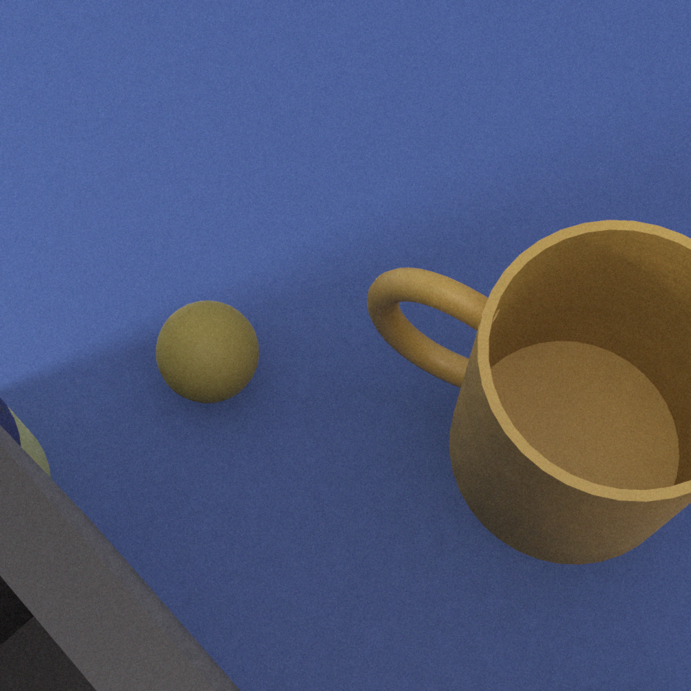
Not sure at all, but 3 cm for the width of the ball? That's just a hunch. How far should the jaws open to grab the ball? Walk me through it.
Distance ≈ 39.3 cm
Endpoints: (155, 352), (258, 352)
Span in pixels = 258 - 155 = 103 px
Focal length ≈ 1200 px
Actual span = distance * span in pixels / focal length = 39.3 * 103 / 1200 = 3.4 cm
